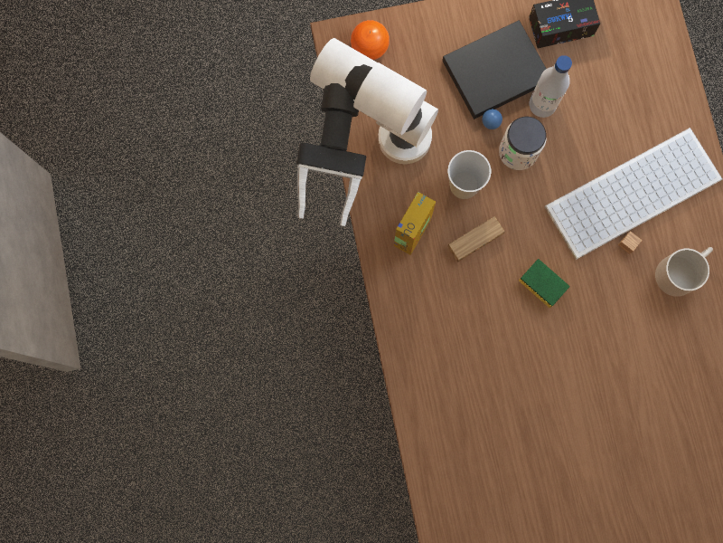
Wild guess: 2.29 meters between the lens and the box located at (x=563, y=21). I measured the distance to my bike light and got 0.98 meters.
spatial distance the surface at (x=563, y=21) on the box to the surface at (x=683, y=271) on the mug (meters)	0.59
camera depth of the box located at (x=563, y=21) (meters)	2.04
